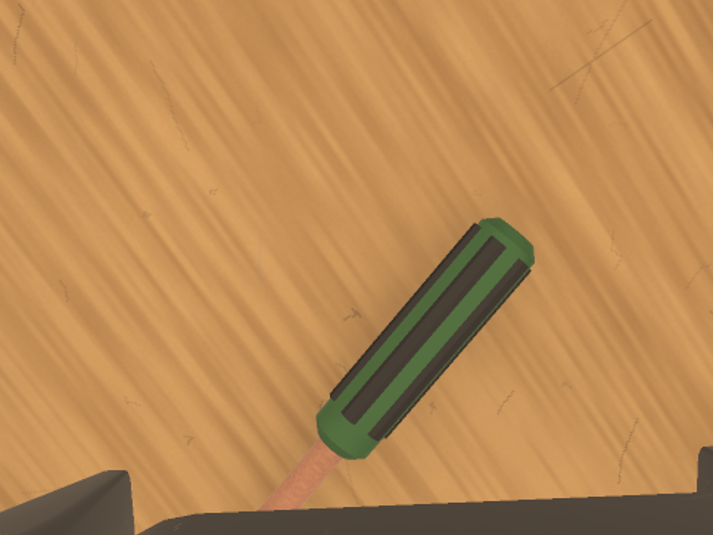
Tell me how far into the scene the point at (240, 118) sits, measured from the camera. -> 195 millimetres
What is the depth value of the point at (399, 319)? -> 188 millimetres
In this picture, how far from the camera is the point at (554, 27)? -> 191 millimetres
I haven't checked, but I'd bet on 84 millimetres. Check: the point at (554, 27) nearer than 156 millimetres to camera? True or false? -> false
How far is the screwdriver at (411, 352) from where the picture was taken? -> 183 millimetres
